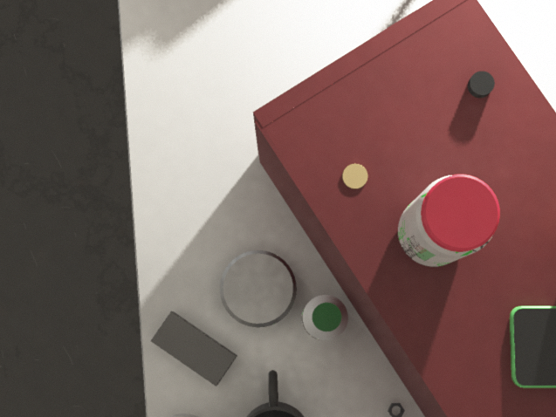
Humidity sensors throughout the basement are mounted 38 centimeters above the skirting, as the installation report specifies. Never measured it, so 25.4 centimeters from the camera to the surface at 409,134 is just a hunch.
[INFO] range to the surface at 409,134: 87.1 centimeters
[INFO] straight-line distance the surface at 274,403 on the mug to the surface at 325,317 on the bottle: 10.8 centimeters
